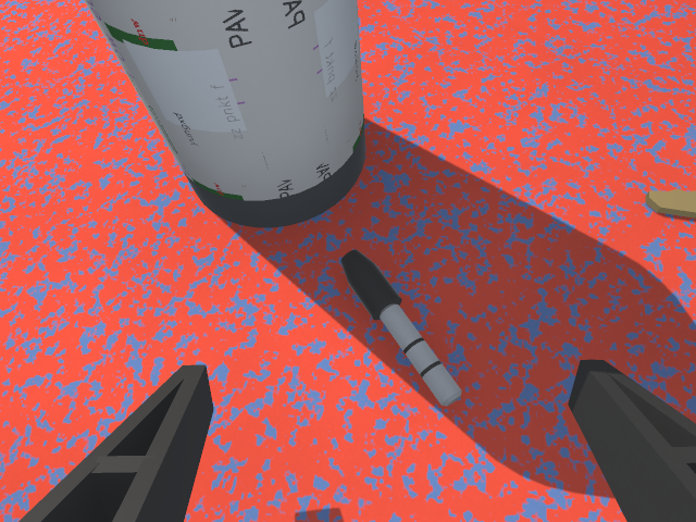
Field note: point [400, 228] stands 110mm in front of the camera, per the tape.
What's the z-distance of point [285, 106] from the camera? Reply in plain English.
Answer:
The distance from the camera to point [285, 106] is 83mm.
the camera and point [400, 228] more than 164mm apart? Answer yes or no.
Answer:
No
